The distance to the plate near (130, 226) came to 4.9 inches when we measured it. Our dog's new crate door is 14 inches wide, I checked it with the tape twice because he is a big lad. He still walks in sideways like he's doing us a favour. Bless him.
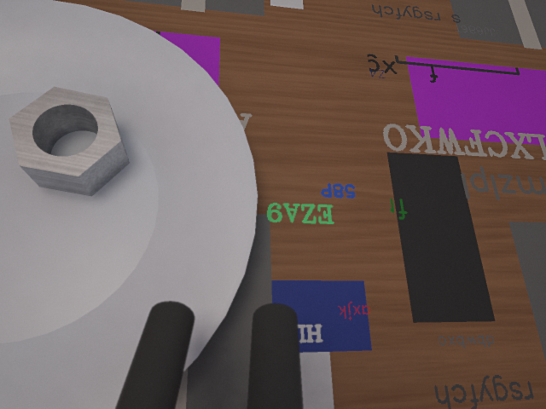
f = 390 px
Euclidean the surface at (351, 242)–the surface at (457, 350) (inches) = 1.9
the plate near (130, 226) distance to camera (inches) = 4.9
